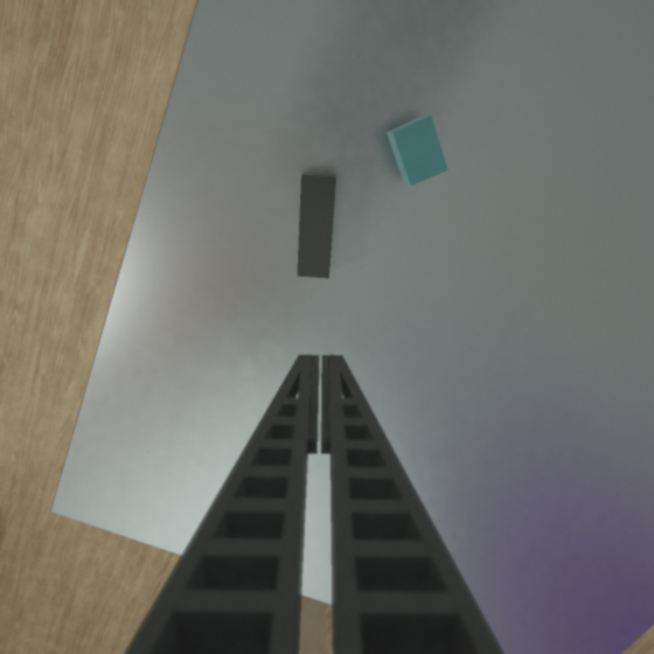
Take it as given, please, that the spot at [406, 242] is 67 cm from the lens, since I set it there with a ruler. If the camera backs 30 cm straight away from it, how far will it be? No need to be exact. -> 97 cm.
